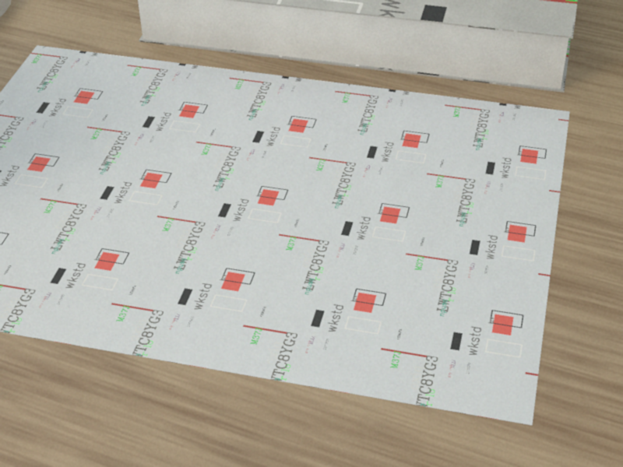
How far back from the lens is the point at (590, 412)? 17.1 inches
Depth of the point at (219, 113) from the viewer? 23.1 inches
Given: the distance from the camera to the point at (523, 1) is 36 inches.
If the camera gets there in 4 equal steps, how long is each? 9 inches
